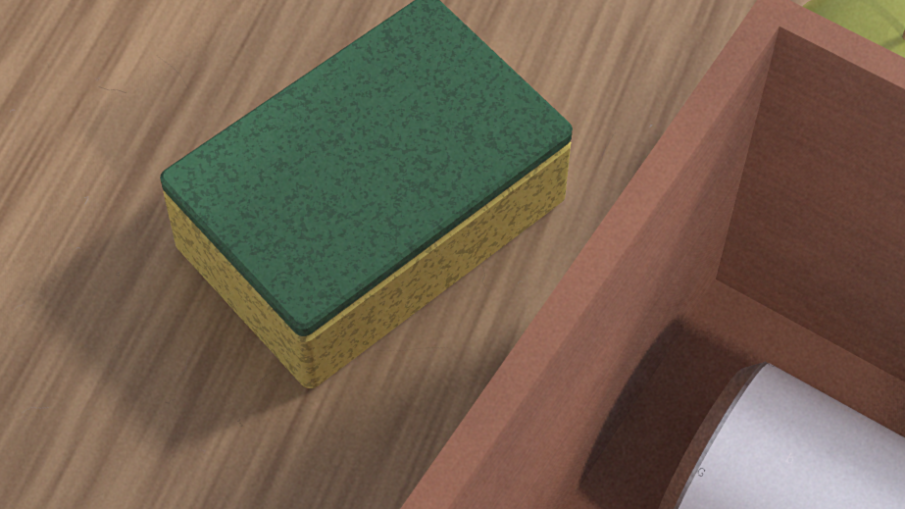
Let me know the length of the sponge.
0.099 m
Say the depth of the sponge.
0.509 m
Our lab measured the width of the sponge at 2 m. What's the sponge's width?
About 0.069 m, going by the photo. Is 2 m a typo?
